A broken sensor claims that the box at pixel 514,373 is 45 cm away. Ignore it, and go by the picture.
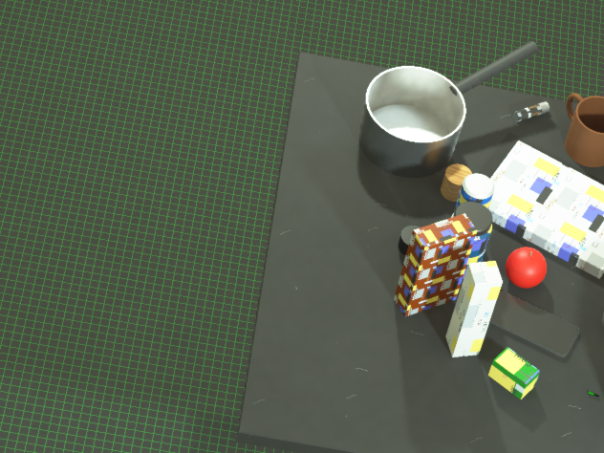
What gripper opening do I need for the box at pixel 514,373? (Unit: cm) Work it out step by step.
Distance: about 395.4 cm
Edges: (495, 358), (533, 387)
Size in pixels = sqrt((533 - 495)^2 + (387 - 358)^2) = 48 px
Focal length: about 2500 px
Physical size = distance * size in pixels / focal length = 395.4 * 48 / 2500 = 7.6 cm
